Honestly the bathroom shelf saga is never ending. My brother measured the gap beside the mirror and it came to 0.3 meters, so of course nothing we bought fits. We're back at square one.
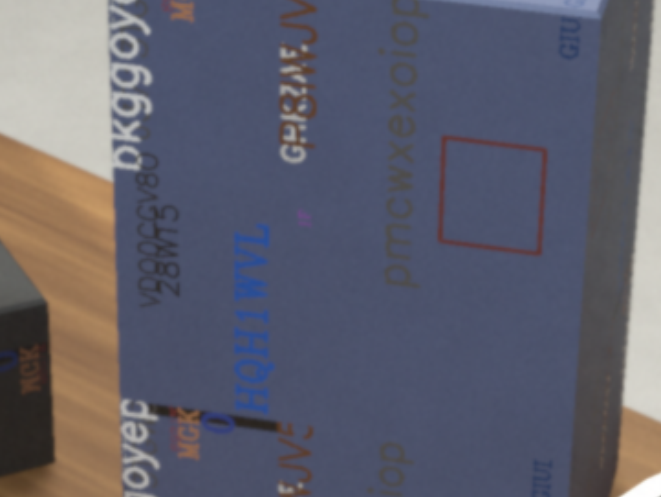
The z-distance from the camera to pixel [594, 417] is 0.451 meters.
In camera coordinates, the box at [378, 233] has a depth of 0.411 meters.
